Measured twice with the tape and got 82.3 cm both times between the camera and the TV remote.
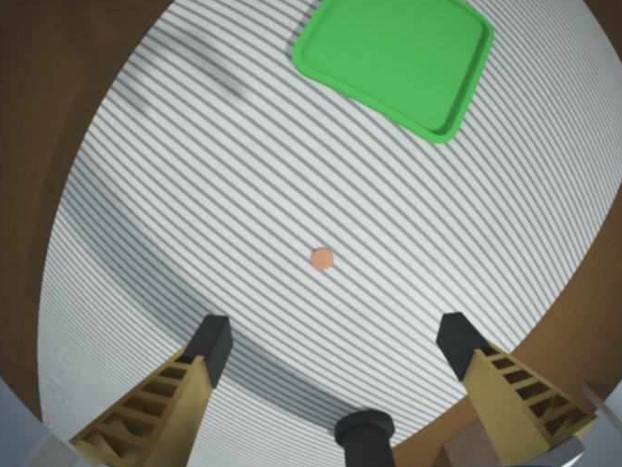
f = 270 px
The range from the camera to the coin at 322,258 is 26.1 cm.
